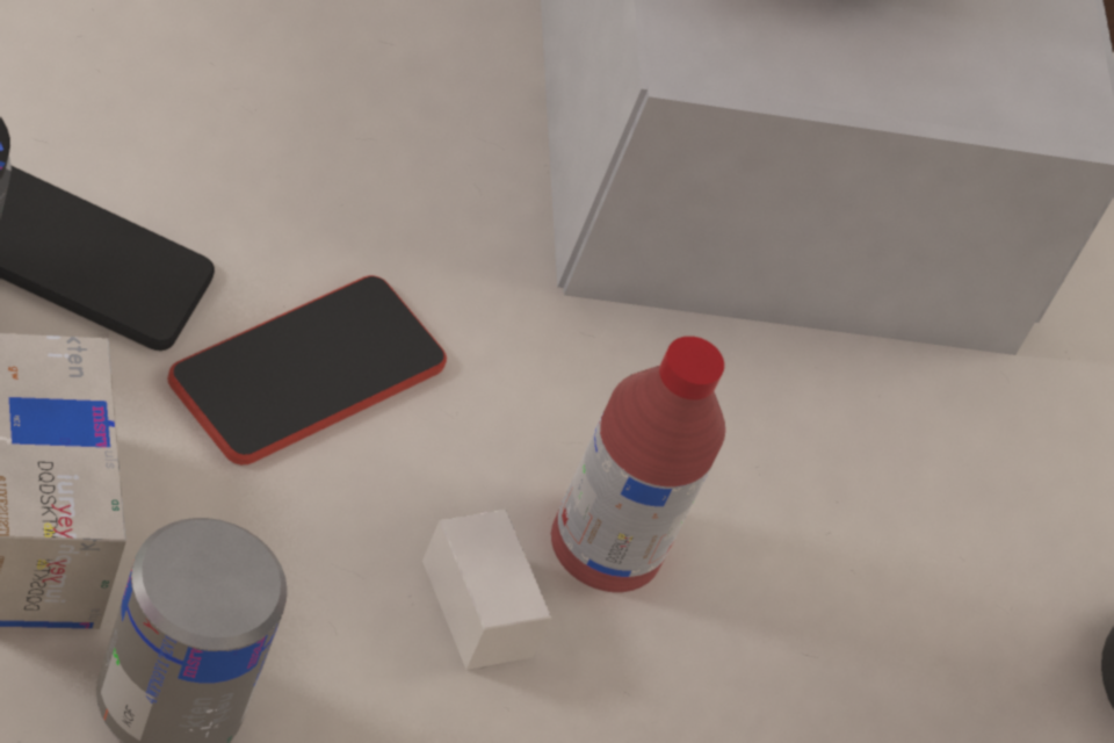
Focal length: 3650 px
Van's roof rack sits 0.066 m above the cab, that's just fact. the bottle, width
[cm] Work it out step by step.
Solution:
Depth ≈ 184.2 cm
Edge pixels: (592, 437), (700, 487)
Span in the image = √((700 − 592)² + (487 − 437)²) = 119 px
Actual span = depth × span in the image ÷ focal length = 184.2 × 119 ÷ 3650 = 6.0 cm
